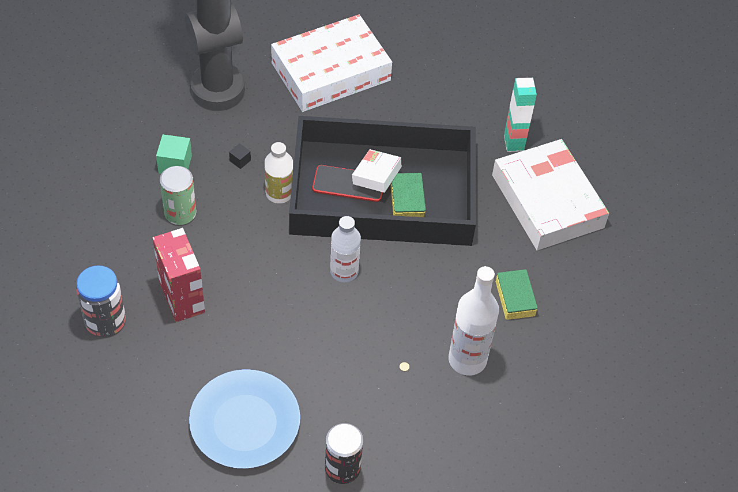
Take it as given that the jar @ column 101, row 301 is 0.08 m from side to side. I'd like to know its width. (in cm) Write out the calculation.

Actual size = 8.0 cm (from the question)
So the width is 8.0 cm.
